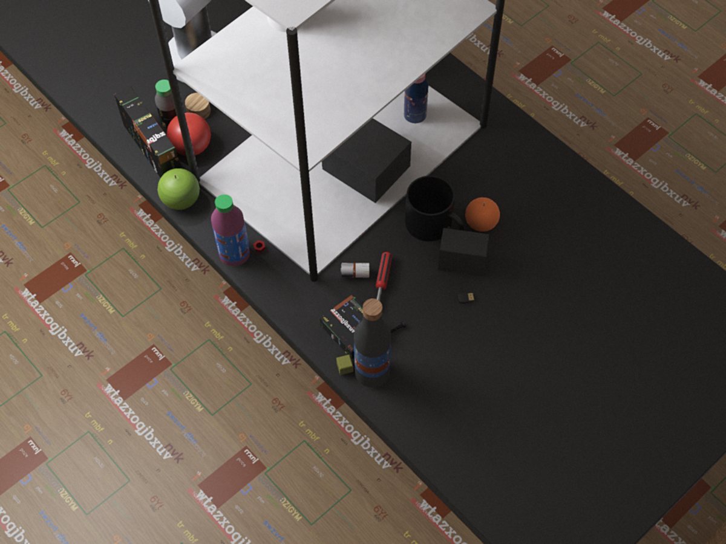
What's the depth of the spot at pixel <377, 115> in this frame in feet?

7.1 feet

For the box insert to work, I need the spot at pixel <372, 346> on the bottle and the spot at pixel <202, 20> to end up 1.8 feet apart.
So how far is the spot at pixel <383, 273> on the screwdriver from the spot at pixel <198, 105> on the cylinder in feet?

1.7 feet

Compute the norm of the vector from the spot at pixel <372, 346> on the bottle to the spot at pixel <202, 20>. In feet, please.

2.6 feet

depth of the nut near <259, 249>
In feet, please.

6.5 feet

